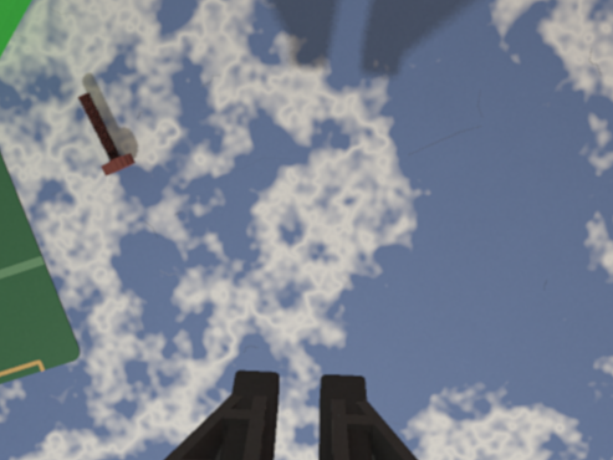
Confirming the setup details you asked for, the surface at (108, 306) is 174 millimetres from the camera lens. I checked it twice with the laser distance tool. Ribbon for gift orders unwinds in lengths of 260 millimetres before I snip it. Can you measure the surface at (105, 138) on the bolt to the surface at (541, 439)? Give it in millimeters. 121 millimetres
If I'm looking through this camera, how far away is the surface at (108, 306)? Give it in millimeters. 174 millimetres
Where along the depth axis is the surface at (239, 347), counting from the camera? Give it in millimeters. 174 millimetres
